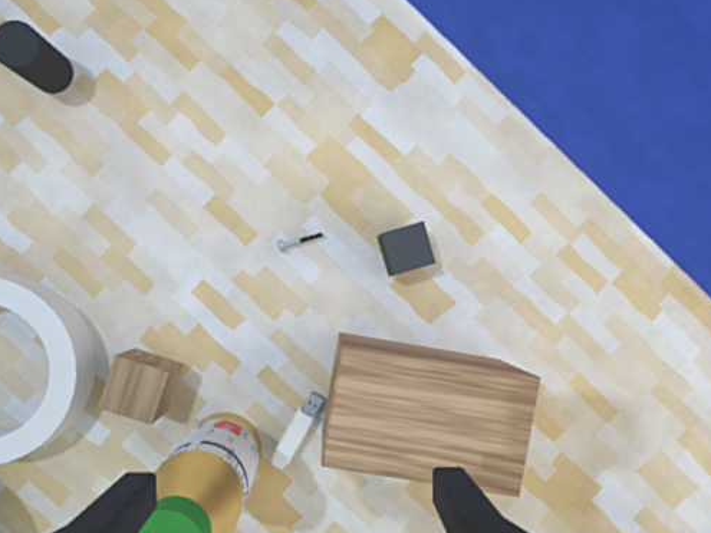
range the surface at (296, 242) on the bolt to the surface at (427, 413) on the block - 12.4 centimetres
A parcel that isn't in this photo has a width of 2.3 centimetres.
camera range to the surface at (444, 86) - 31.3 centimetres
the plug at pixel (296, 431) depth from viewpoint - 28.8 centimetres
